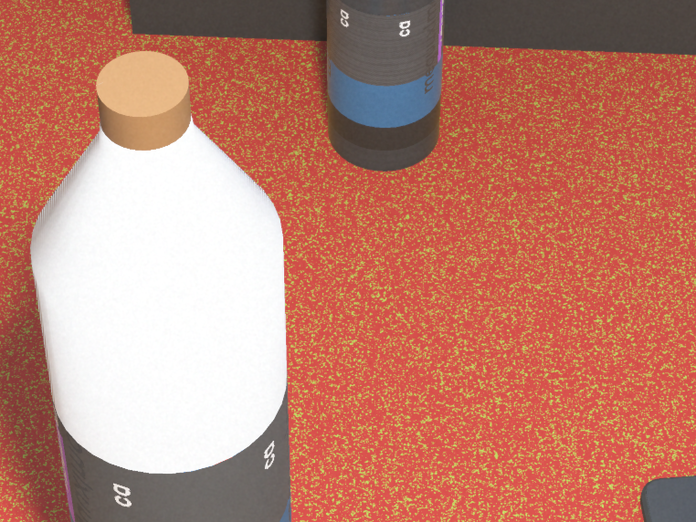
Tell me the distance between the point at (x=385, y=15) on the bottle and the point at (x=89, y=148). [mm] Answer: It comes to 316 mm.
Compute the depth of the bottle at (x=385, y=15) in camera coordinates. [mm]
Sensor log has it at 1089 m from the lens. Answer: Roughly 1089 mm. The 1089 m figure must have the wrong number or unit.
